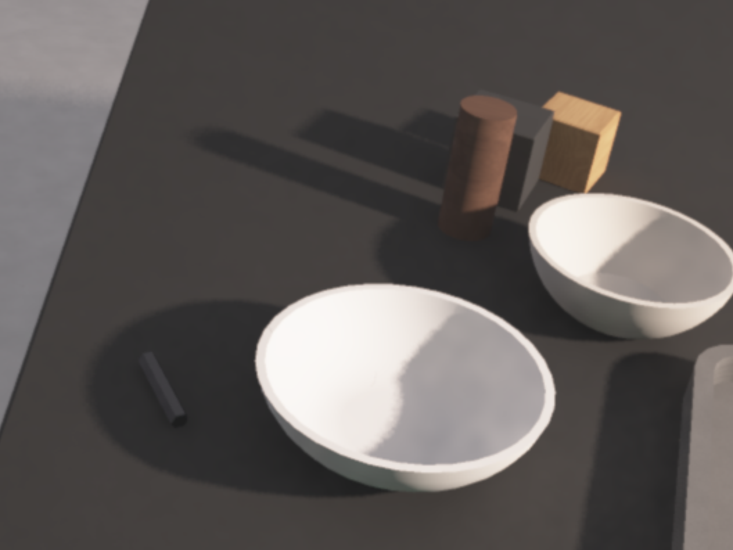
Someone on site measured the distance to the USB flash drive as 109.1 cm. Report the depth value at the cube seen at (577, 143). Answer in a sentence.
The z-distance from the camera to the cube seen at (577, 143) is 54.1 cm.
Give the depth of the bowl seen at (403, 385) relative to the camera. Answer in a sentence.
Along the camera's viewing axis, the bowl seen at (403, 385) is 39.8 cm out.
